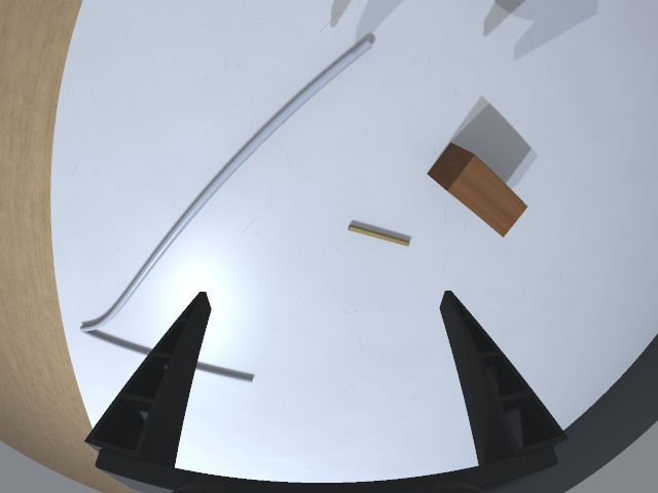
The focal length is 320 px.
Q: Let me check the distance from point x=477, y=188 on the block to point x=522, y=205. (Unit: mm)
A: 44 mm.
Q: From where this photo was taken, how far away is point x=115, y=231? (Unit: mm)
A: 227 mm.
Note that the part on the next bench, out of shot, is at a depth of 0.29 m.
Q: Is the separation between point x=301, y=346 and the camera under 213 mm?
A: No.
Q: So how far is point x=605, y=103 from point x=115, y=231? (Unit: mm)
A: 449 mm.
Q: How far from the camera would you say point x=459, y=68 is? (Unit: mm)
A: 188 mm.
